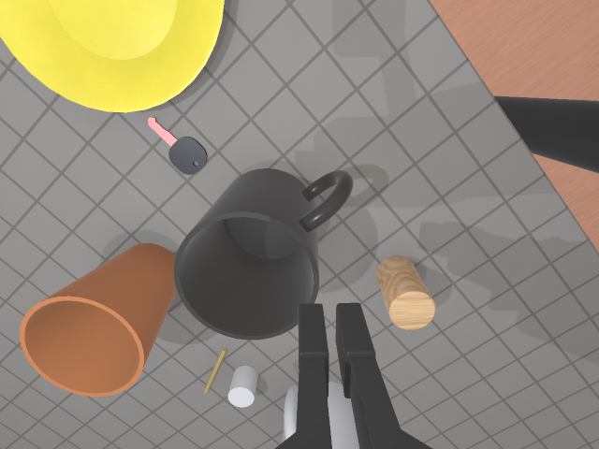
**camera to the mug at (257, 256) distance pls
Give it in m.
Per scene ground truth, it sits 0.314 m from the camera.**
0.314 m

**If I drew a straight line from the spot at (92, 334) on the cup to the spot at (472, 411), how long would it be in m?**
0.371 m

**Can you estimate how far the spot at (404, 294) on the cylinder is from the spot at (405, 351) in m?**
0.121 m

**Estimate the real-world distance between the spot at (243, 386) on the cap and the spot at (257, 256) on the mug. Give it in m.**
0.128 m

